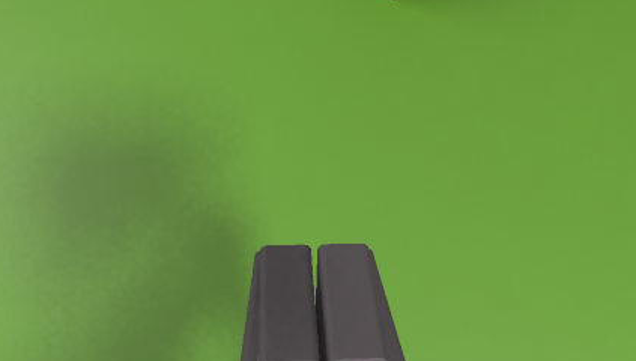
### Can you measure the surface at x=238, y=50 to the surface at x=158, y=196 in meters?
0.077 m

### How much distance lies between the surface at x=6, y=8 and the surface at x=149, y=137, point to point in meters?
0.11 m

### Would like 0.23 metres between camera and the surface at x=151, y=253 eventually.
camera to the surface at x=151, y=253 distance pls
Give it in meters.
0.232 m

